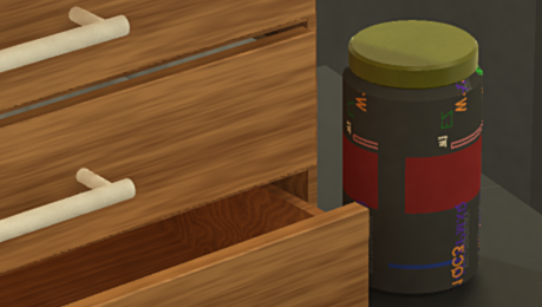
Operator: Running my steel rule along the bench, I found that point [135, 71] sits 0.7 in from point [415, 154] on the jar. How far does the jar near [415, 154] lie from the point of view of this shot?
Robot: Estimated at 5.2 feet.
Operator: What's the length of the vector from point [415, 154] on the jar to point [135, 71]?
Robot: I think there's been a mix-up: it looks like 0.7 feet, not 0.7 in.
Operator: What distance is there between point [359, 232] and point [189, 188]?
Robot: Close to 0.3 feet.
